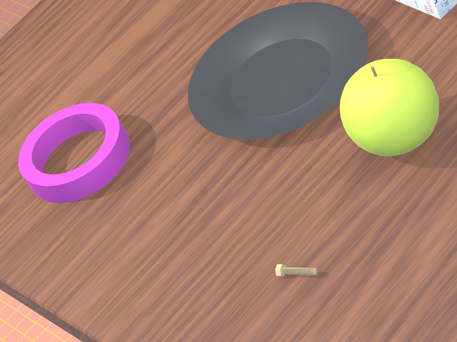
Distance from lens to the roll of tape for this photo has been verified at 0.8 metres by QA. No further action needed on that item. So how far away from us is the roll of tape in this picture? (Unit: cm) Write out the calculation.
Depth = 80.0 cm (from the question)
So the depth is 80.0 cm.
